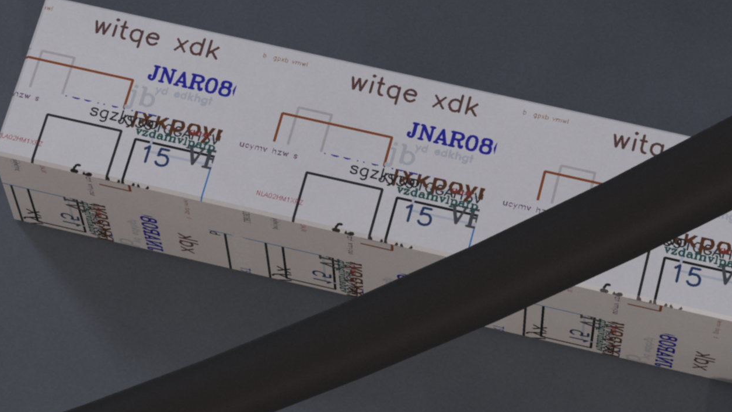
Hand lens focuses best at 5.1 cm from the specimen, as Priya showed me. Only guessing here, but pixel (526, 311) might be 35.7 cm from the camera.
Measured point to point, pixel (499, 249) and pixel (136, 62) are 29.2 cm apart.
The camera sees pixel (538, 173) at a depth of 66.5 cm.
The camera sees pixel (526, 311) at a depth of 67.5 cm.
